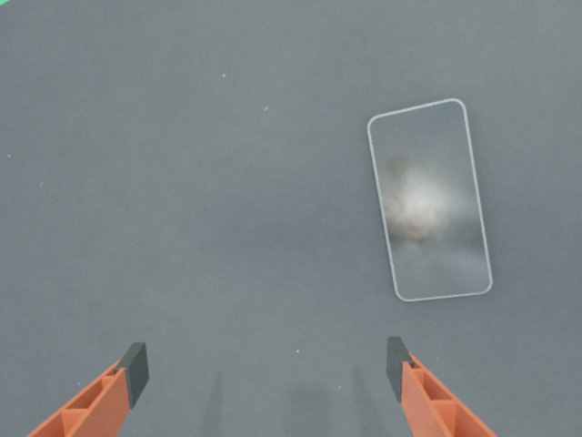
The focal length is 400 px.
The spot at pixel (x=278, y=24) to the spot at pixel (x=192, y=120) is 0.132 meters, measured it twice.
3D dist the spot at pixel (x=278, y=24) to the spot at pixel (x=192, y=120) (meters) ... 0.132
